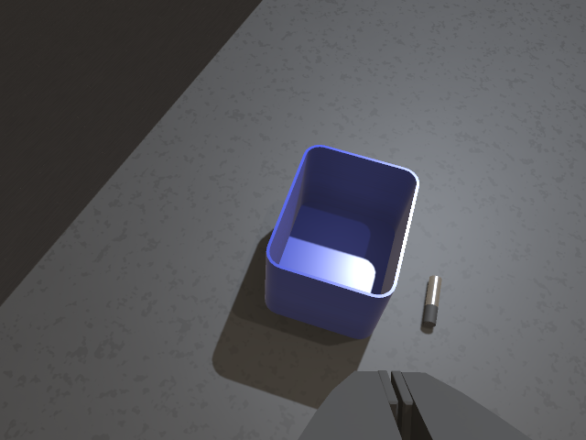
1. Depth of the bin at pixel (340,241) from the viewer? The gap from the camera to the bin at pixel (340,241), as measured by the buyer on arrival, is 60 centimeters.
The answer is 60 centimeters.
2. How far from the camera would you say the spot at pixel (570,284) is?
59.2 centimeters.
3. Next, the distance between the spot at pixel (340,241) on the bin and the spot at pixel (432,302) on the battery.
I get 12 centimeters.
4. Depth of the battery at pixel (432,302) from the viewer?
55.6 centimeters from the camera.
